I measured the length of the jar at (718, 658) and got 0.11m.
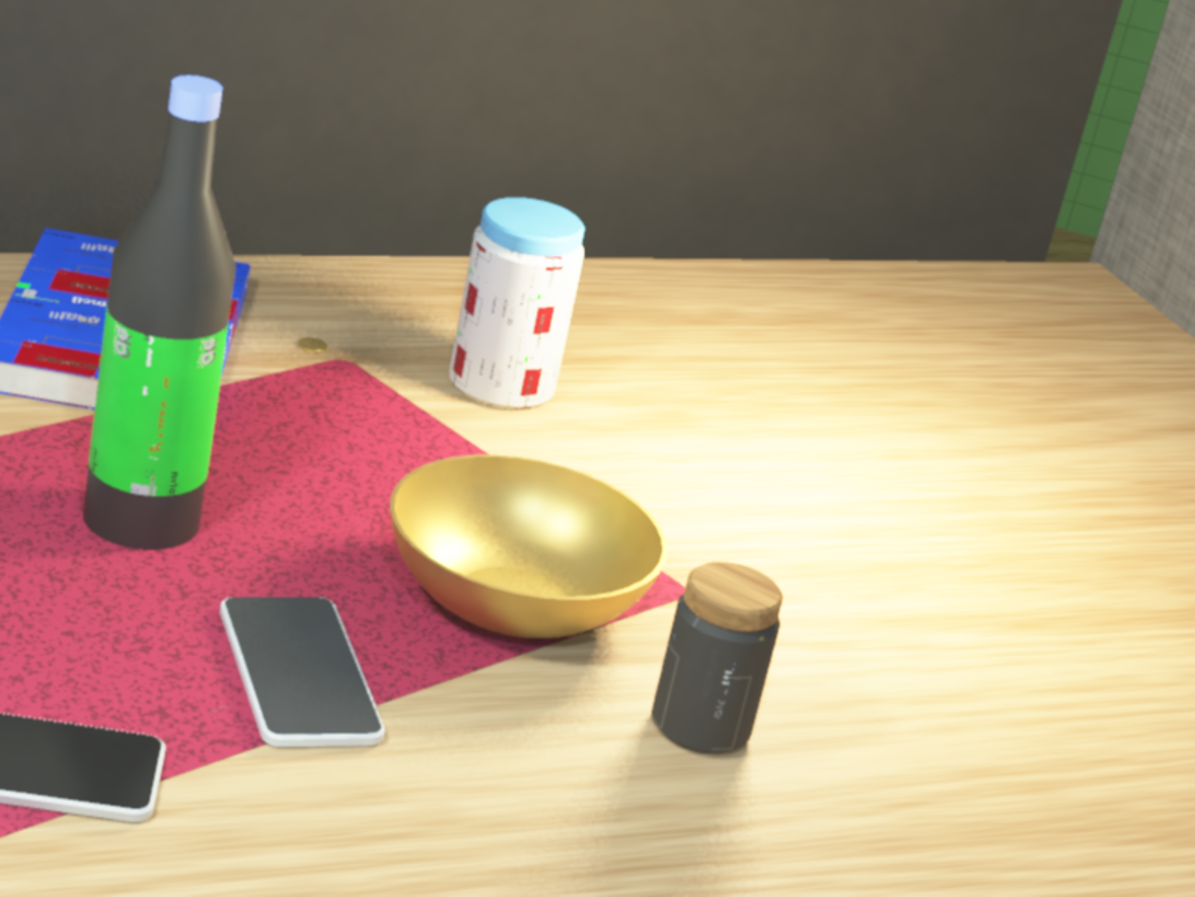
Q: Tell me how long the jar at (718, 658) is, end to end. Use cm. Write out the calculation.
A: True size ≈ 11.0 cm (given)
So the length is 11.0 cm.
